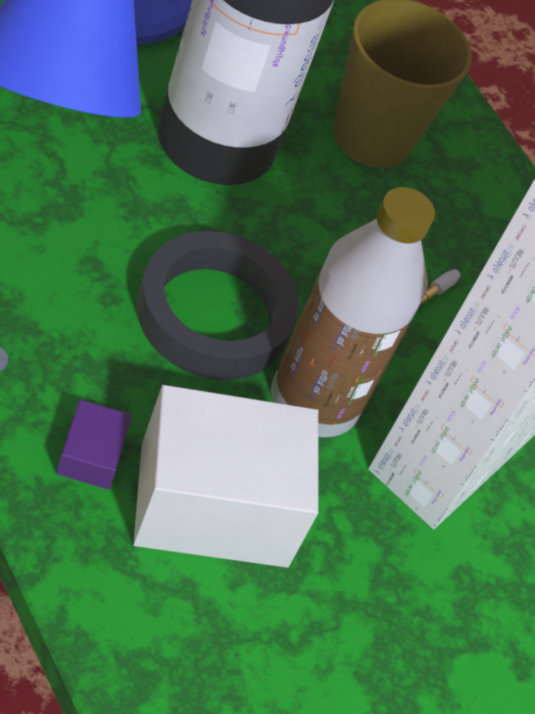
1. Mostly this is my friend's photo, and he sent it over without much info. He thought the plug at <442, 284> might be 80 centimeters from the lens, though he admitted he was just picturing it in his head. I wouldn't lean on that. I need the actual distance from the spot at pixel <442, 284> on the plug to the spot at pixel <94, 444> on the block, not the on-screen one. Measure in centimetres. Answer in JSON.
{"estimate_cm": 29}
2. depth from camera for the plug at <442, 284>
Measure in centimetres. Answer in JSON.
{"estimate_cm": 110}
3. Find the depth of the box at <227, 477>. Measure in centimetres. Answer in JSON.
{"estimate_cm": 90}
